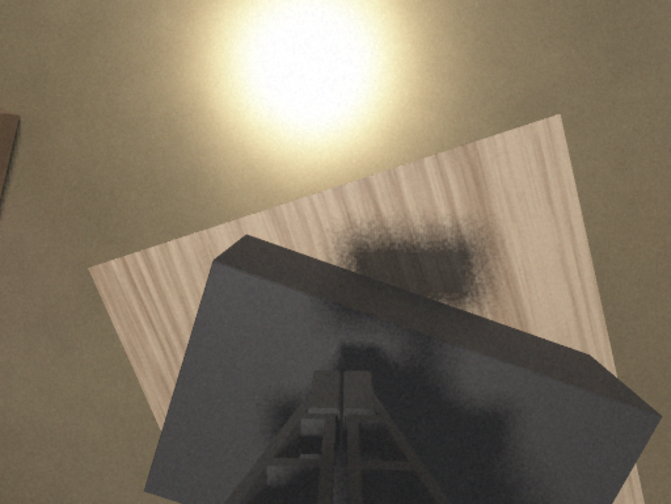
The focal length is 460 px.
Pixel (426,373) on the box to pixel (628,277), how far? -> 5.7 inches
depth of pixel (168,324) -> 10.9 inches
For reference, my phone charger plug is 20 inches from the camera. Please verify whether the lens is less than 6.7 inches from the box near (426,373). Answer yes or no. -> no
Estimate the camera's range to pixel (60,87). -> 9.8 inches
